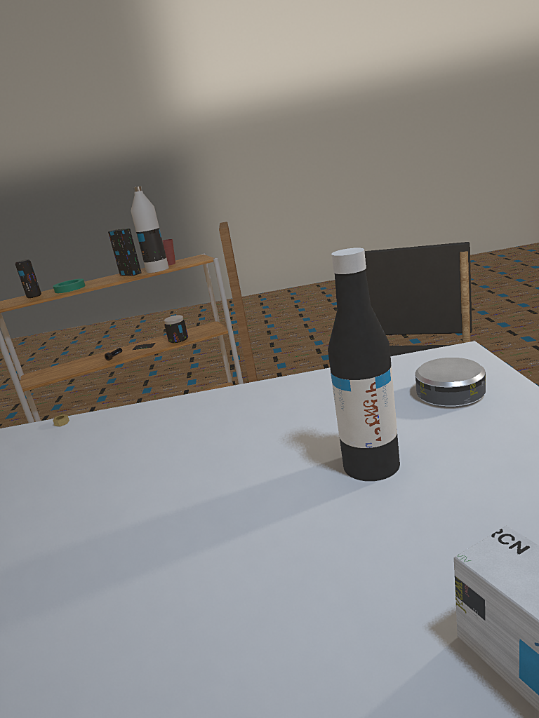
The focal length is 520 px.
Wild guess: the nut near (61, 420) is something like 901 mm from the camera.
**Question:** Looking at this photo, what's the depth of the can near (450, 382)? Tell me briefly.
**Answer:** The depth of the can near (450, 382) is 630 mm.

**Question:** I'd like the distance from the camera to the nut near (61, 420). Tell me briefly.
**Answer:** The depth of the nut near (61, 420) is 781 mm.

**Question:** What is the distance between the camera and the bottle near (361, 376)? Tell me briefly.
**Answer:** Relative to the camera, the bottle near (361, 376) sits at a depth of 488 mm.

